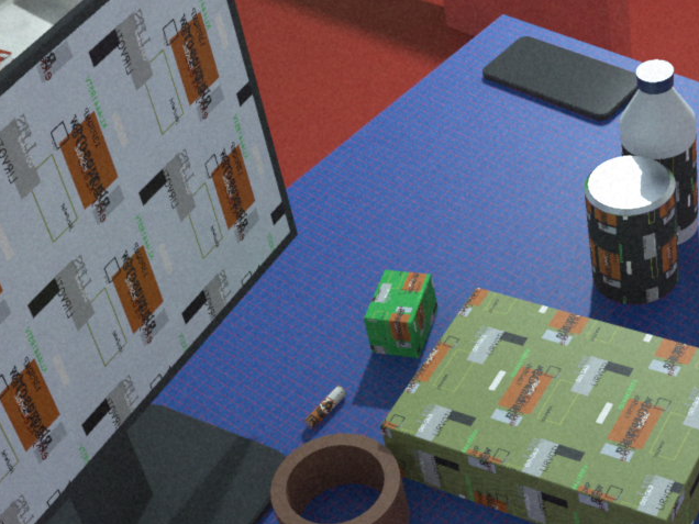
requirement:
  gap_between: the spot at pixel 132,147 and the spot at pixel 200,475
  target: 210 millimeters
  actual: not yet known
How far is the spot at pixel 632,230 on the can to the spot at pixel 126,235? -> 414 millimeters
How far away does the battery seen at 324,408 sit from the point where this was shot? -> 1245 millimeters
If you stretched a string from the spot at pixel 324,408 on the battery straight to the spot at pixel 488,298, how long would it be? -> 163 millimeters
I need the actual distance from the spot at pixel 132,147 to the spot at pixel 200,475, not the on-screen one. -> 299 millimeters
